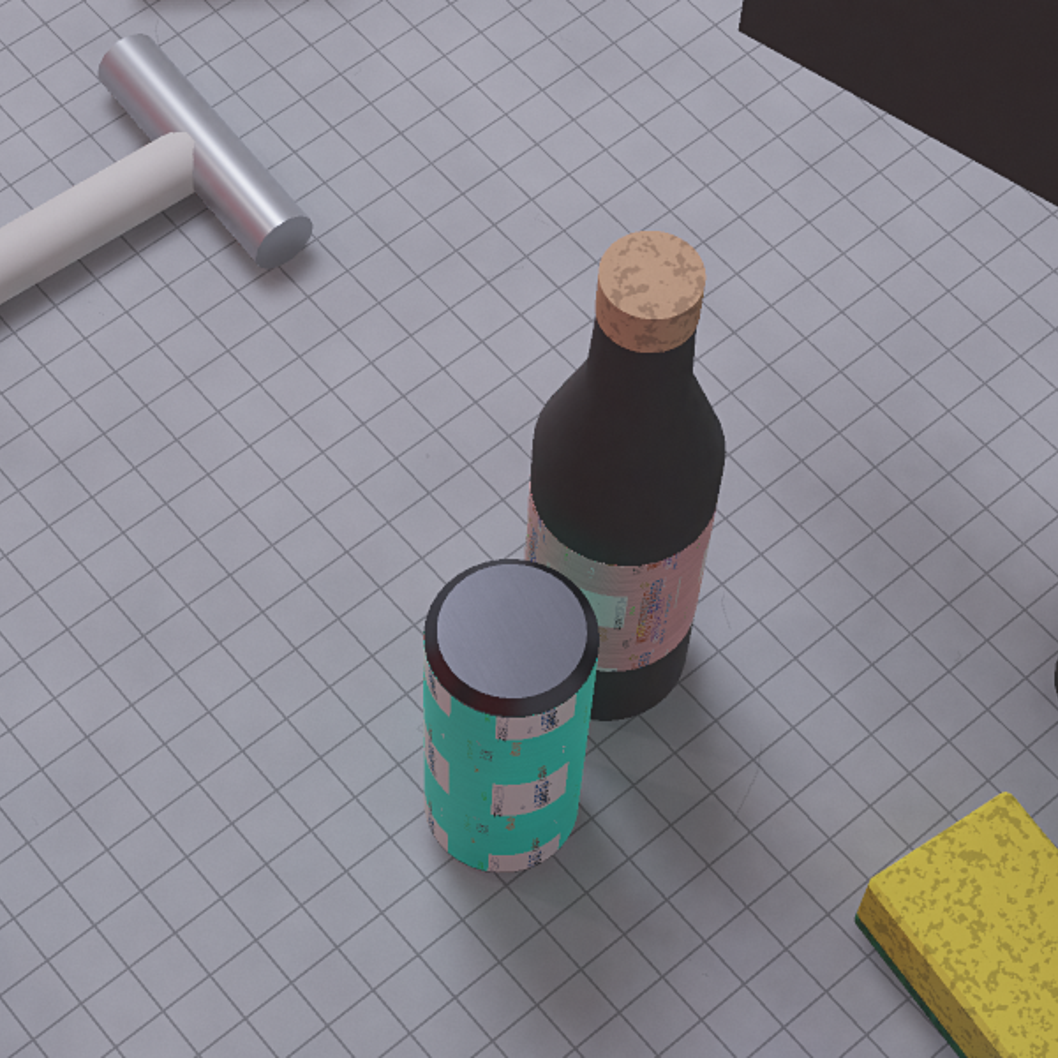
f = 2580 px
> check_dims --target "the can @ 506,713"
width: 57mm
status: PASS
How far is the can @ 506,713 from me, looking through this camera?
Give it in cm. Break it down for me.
Actual size = 5.7 cm (from the question)
Opposite edges: (424, 715), (589, 715)
Size in the image = 589 - 424 = 165 px
Distance from the camera = focal length * actual size / size in the image = 2580 * 5.7 / 165 = 89.1 cm
